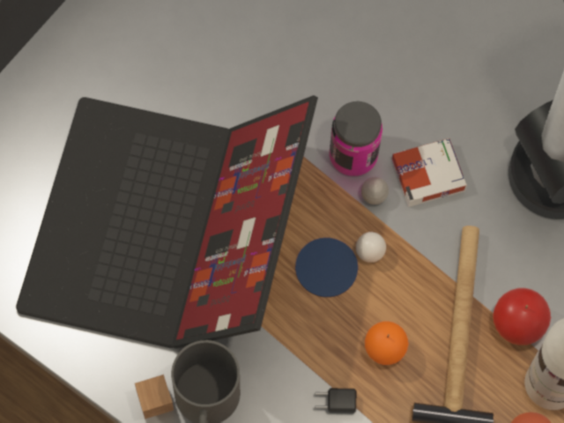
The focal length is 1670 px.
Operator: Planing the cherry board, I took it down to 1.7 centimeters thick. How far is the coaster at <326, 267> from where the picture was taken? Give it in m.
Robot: about 2.38 meters
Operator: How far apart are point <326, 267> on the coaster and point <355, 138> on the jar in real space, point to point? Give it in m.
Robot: about 0.19 meters
